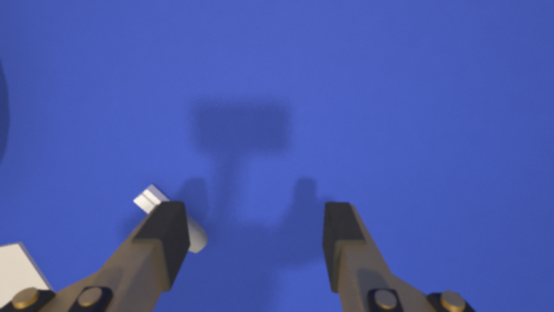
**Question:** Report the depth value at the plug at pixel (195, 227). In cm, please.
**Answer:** 17 centimeters.

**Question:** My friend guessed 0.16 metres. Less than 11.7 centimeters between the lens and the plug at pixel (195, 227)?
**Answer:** Nope.

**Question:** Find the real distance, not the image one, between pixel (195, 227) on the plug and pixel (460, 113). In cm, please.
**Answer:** 16.4 centimeters.

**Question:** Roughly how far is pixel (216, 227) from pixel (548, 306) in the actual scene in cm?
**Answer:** 25.2 centimeters.

